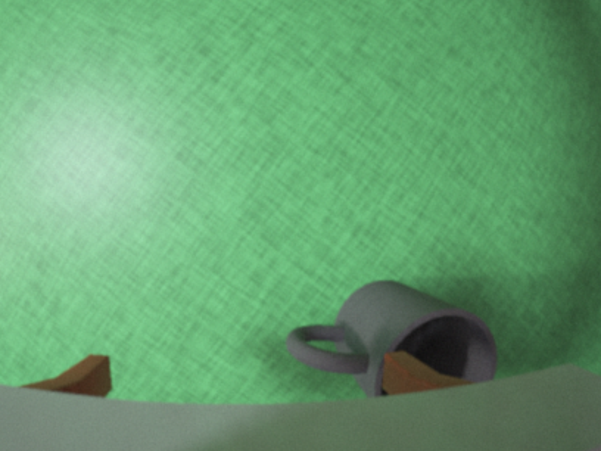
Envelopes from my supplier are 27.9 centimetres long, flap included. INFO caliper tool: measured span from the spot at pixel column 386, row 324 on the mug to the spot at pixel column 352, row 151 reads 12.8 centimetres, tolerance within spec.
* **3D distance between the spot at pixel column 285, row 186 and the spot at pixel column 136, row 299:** 13.1 centimetres.
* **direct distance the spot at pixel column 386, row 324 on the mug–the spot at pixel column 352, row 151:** 12.8 centimetres.
